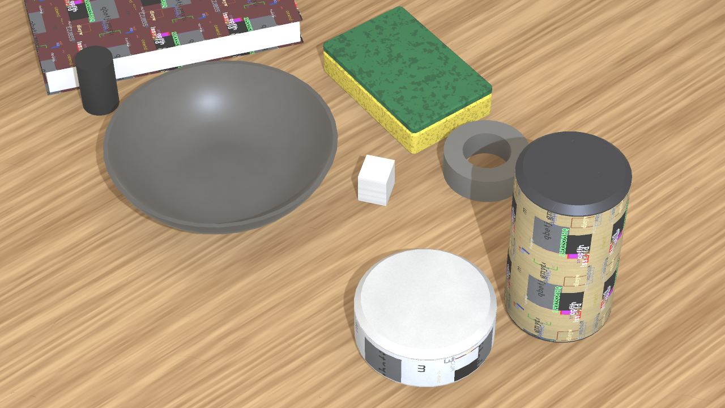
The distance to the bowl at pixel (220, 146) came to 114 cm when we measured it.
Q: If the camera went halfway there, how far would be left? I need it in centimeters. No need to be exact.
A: 57
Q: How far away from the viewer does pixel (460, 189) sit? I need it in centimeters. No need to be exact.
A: 111
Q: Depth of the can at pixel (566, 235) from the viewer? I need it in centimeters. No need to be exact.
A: 96
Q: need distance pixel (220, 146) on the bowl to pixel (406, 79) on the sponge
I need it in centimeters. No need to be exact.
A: 13
